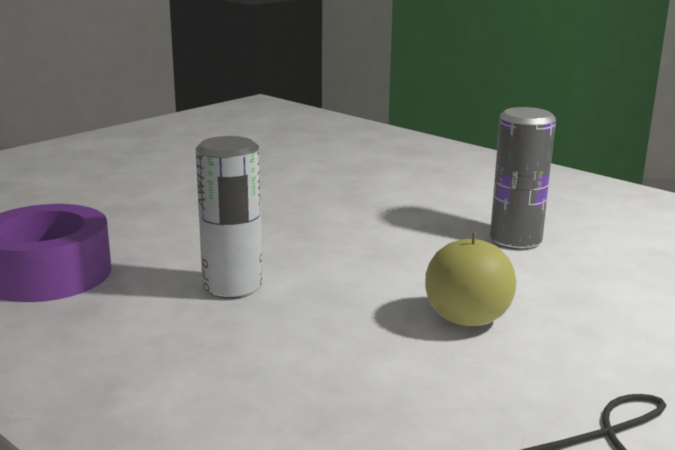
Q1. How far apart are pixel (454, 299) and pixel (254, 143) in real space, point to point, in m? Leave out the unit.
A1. 0.21

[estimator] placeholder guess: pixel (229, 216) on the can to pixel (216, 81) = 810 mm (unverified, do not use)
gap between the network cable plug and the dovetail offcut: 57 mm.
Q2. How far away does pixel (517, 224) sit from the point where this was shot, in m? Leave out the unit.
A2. 0.846

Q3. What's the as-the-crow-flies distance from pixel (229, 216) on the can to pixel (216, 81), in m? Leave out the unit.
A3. 2.826

